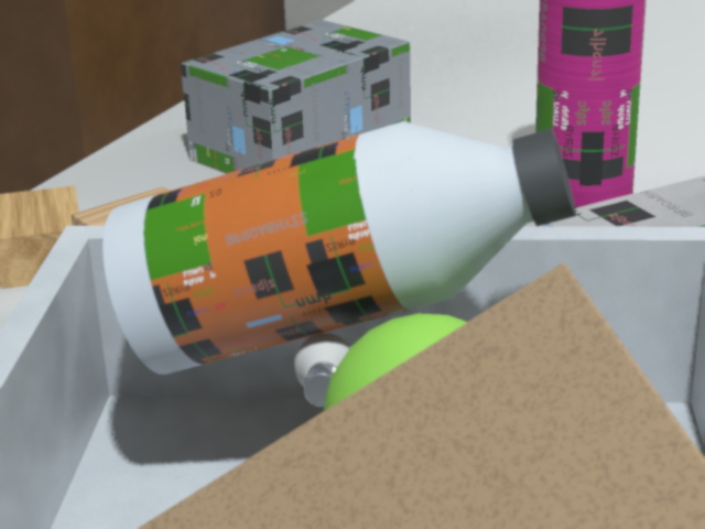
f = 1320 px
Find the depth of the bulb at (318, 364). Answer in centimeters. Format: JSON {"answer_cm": 43.7}
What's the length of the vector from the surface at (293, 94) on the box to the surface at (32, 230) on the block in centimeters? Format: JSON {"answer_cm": 16.9}
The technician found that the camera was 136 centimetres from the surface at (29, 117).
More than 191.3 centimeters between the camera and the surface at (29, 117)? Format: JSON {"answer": false}
